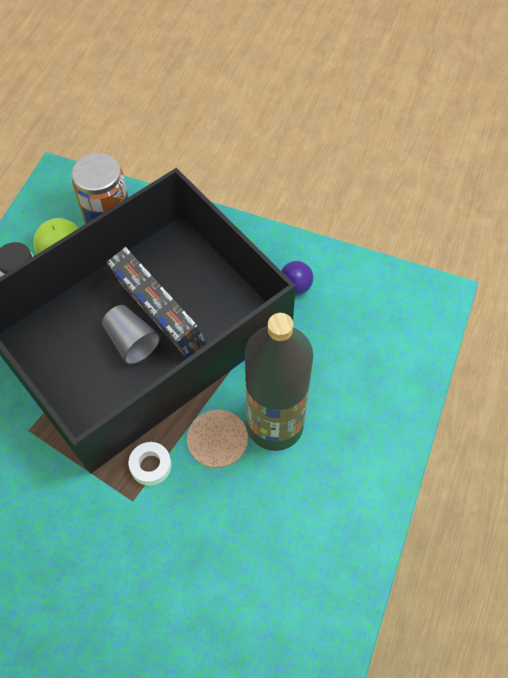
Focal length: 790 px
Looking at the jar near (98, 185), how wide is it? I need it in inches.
3.2 inches

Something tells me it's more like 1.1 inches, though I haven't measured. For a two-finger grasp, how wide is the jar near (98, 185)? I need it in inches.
3.2 inches

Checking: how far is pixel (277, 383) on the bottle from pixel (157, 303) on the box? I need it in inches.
12 inches

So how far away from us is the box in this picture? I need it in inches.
47.4 inches

